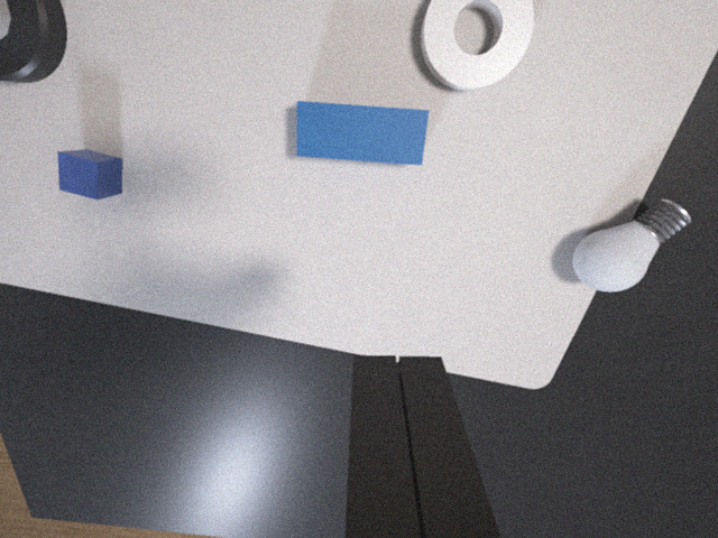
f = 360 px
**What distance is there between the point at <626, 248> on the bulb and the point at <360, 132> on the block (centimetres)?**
21.1 centimeters.

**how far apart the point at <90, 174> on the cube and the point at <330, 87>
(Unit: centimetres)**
19.4 centimeters.

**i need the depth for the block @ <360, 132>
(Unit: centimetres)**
25.6 centimeters.

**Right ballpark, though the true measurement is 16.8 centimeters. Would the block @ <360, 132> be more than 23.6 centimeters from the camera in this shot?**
No.

